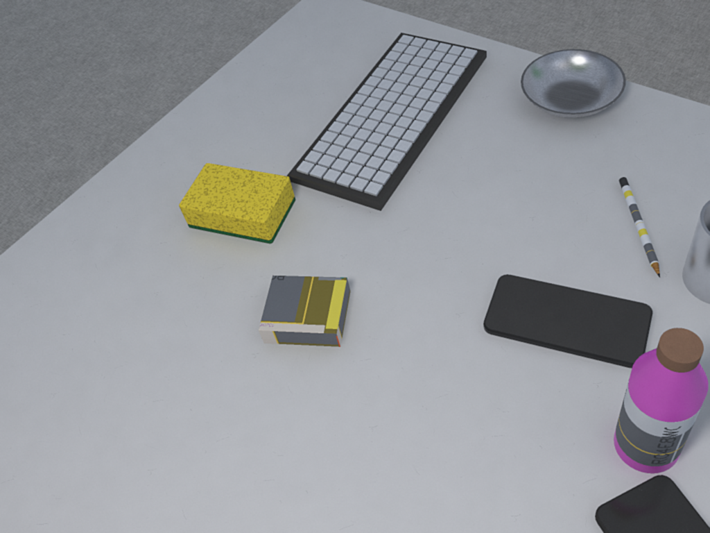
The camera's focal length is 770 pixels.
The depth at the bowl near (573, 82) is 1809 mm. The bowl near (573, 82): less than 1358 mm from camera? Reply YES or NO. NO.
